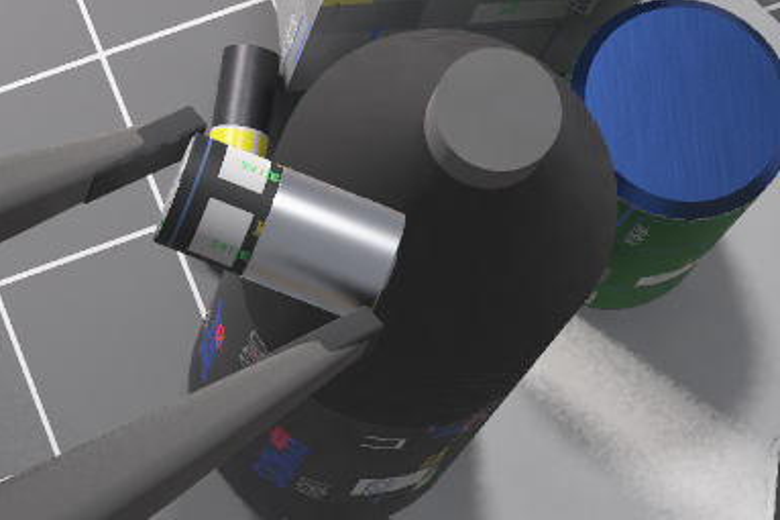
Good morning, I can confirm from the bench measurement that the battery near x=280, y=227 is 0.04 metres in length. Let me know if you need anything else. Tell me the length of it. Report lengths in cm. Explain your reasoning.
Actual span = 4.0 cm, as given
No estimate is needed, so the answer is 4.0 cm.
